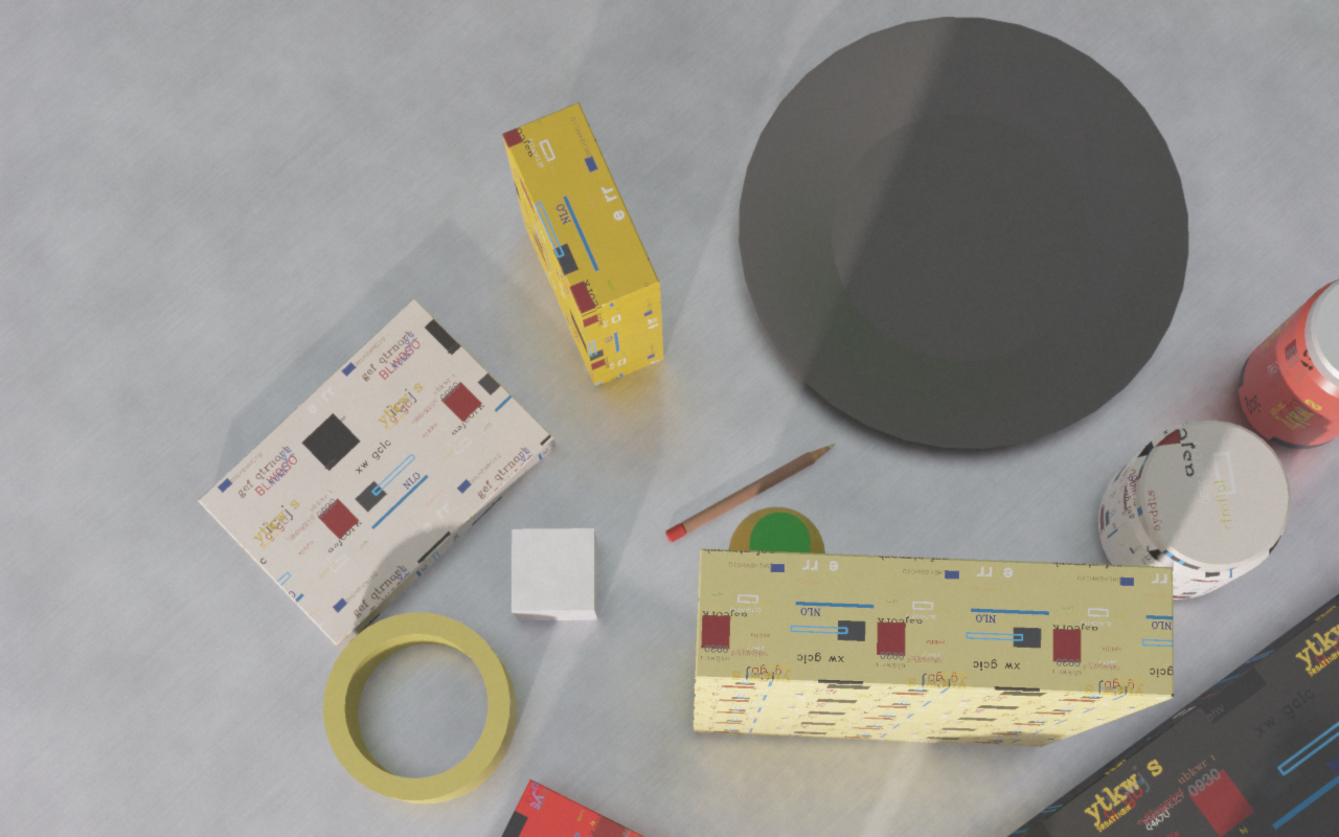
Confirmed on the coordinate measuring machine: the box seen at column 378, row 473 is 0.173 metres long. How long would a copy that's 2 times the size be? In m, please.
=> 0.346 metres
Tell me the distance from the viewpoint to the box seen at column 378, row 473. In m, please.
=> about 1.269 metres
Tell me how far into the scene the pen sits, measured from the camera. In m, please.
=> about 1.282 metres
